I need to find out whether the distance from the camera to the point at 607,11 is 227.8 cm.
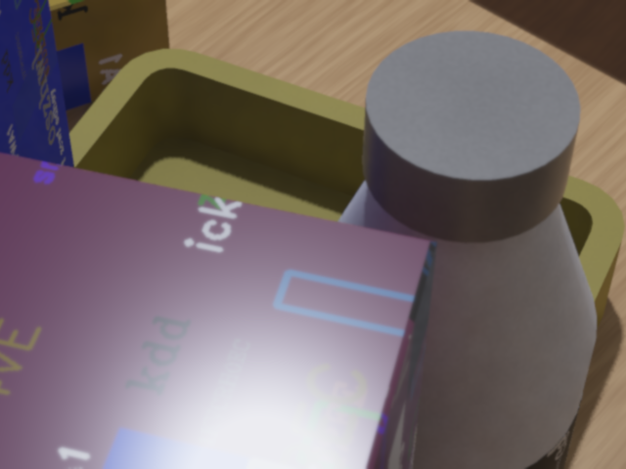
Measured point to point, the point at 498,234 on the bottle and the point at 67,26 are 22.3 cm apart.
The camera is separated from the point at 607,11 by 187.6 cm.
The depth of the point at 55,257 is 19.1 cm.
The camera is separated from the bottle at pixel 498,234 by 21.4 cm.
